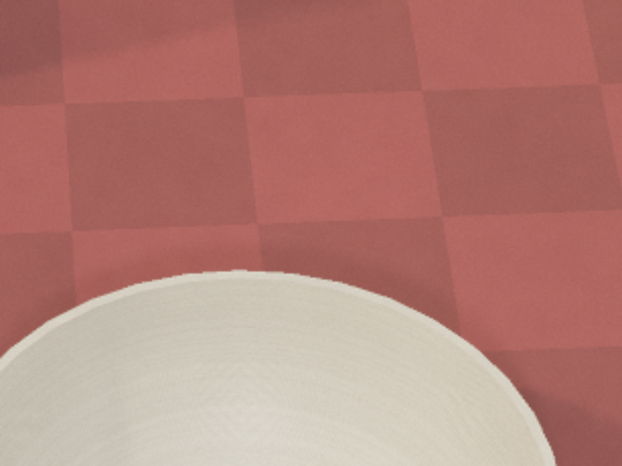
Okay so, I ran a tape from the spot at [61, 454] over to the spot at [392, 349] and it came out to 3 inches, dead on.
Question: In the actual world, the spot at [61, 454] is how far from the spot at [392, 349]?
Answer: 3 inches

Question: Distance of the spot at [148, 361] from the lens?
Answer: 31 inches

